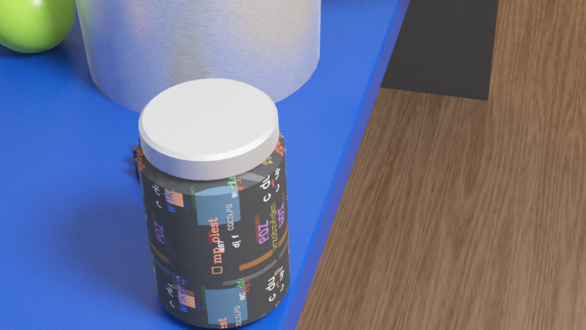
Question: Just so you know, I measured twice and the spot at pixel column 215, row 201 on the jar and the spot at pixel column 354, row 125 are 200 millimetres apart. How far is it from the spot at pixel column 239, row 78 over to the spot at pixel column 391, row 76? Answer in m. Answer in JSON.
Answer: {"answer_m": 1.483}

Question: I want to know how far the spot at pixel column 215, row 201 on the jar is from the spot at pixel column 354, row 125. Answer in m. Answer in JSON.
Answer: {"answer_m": 0.2}

